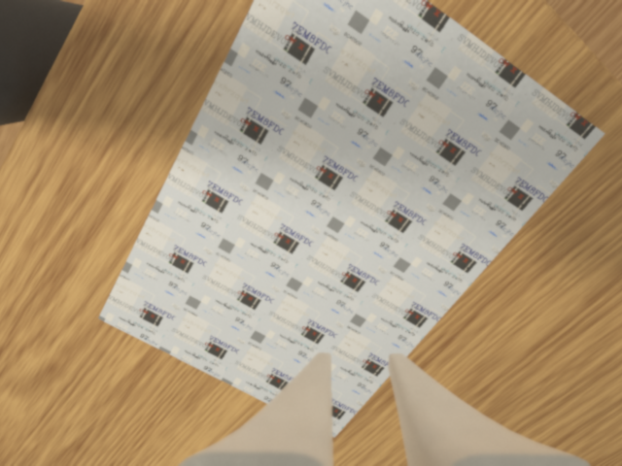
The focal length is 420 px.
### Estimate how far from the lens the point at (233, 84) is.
It's roughly 0.248 m from the lens.

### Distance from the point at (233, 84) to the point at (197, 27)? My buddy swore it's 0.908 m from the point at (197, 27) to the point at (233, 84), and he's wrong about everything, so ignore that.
roughly 0.035 m

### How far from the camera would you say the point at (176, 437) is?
Maybe 0.363 m.

